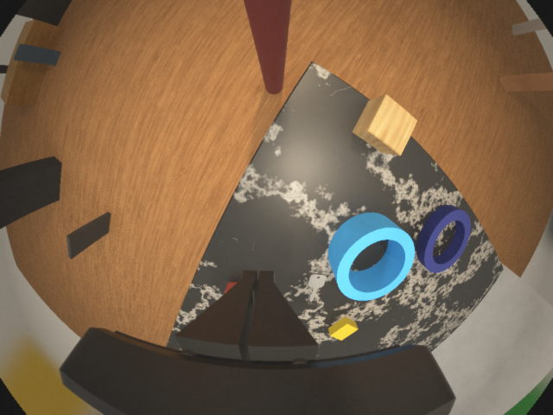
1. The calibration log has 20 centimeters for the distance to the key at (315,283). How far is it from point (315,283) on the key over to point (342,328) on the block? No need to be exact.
I get 8 centimeters.
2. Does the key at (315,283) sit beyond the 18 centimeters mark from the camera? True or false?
true
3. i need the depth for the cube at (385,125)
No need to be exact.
12 centimeters.
